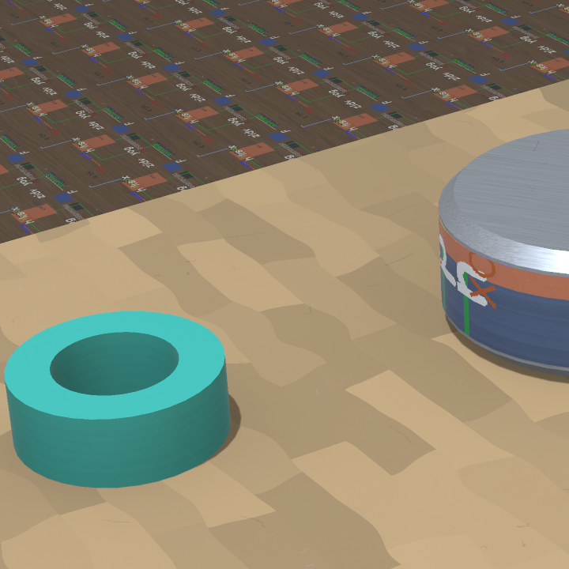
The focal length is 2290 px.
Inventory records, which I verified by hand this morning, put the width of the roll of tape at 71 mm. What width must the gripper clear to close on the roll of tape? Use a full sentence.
The span of the roll of tape from edge to edge is 71 mm.

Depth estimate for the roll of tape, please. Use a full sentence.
The roll of tape has a depth from the camera of 718 mm.

